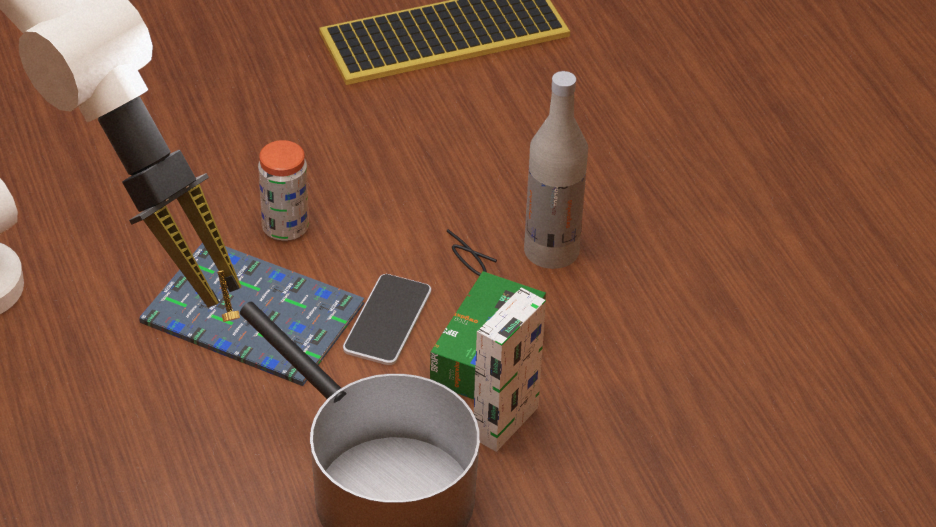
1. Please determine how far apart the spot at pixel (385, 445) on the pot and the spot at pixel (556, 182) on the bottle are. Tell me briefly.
Approximately 0.42 m.
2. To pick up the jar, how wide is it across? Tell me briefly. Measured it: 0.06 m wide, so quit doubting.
From what you told me, 0.06 m.
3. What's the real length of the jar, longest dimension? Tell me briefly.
It's 0.13 m long.
